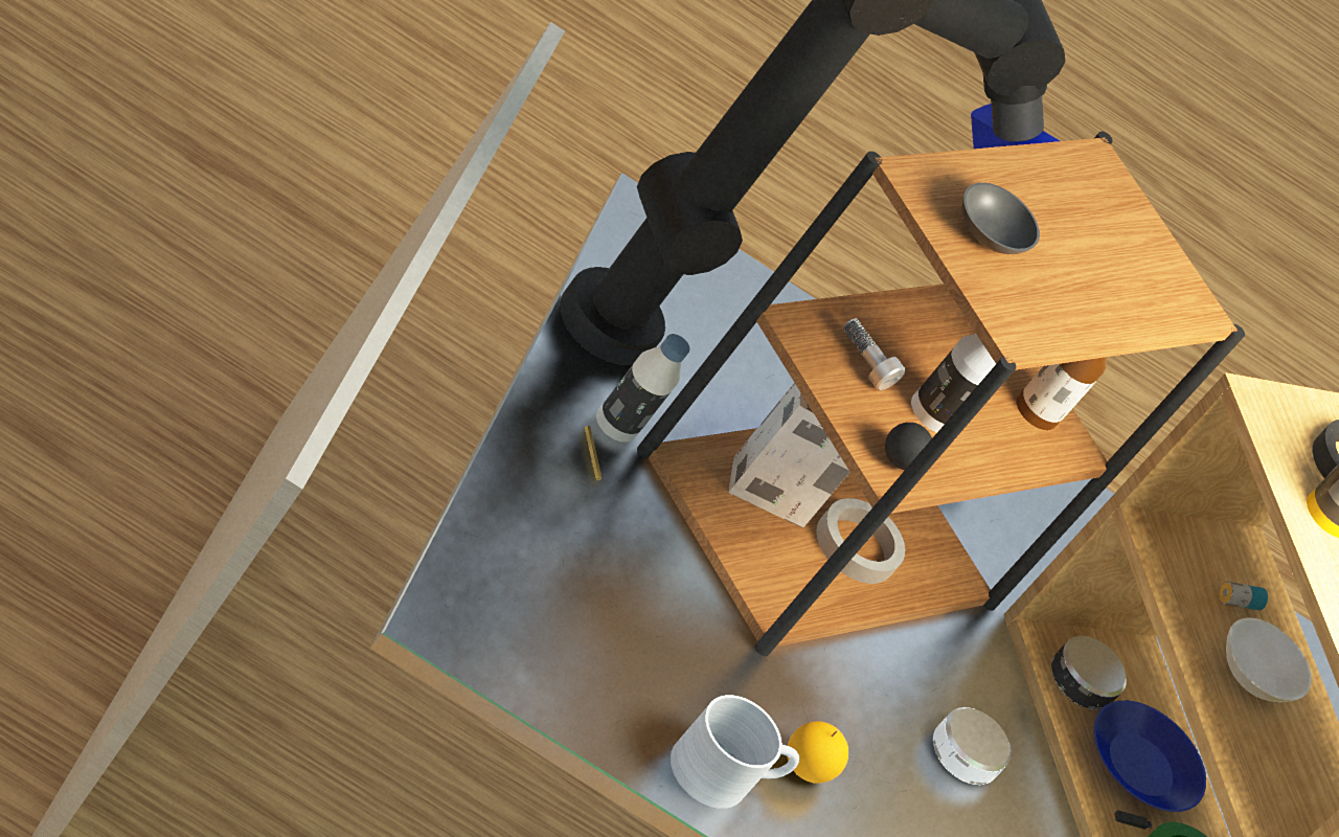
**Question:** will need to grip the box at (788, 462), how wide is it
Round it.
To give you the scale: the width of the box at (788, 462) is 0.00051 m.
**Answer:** I think there's been a mix-up: it looks like 0.1 m, not 0.00051 m.

